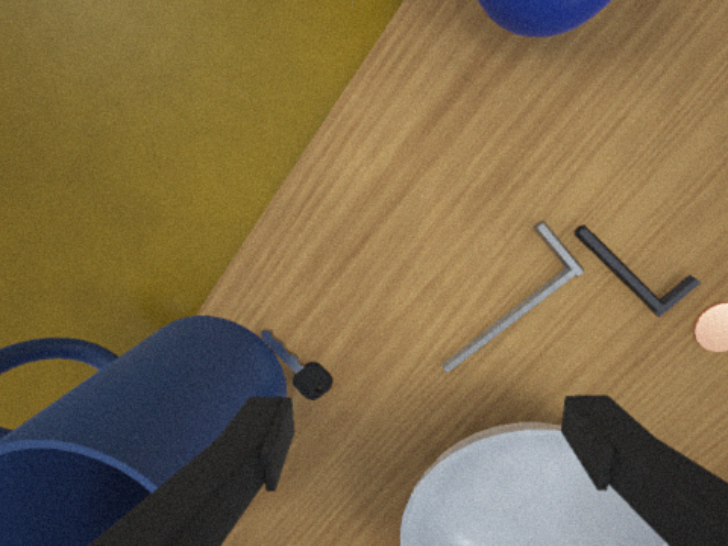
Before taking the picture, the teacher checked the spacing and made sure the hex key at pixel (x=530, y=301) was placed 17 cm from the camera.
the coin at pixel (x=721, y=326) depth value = 16.7 cm
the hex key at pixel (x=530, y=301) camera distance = 17 cm
